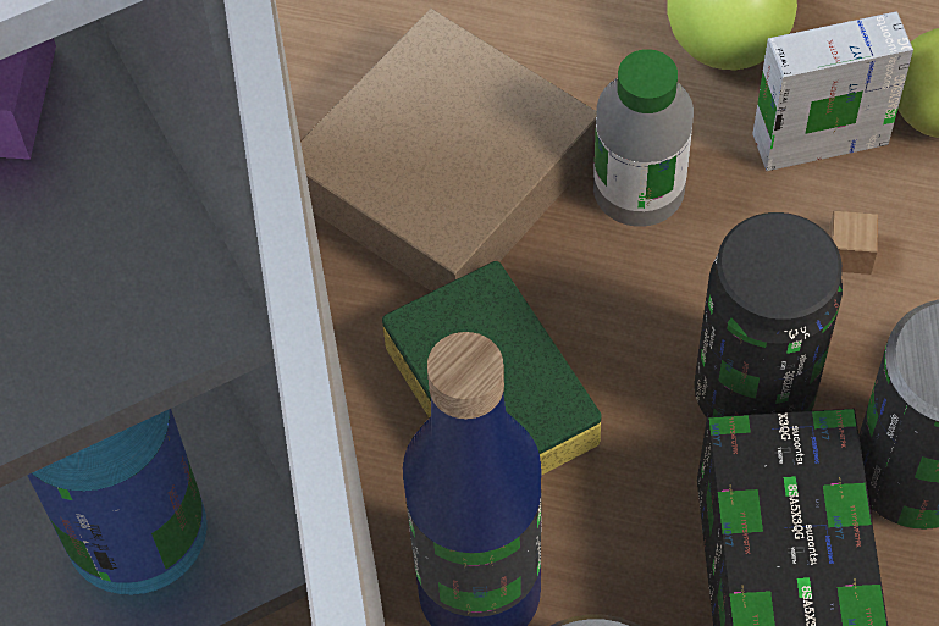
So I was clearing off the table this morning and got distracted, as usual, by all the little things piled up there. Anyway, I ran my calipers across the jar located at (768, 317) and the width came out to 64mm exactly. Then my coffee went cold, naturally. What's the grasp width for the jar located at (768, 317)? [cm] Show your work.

Real size ≈ 6.4 cm (from the question)
There's nothing to calculate: the width is 6.4 cm.
